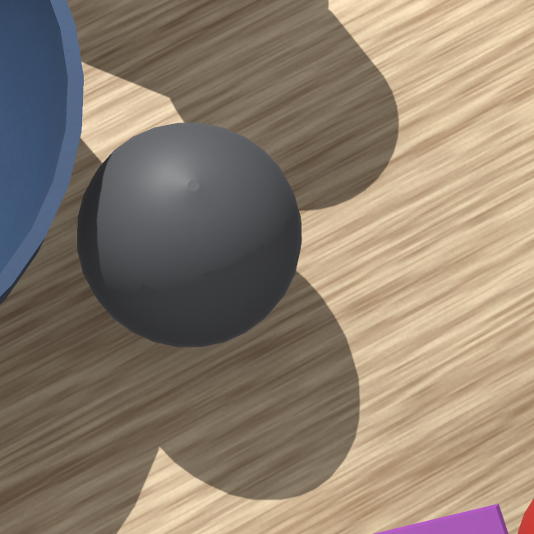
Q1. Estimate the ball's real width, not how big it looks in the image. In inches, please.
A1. 1.7 in

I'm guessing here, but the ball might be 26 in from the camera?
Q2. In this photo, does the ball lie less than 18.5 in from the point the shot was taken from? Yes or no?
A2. no

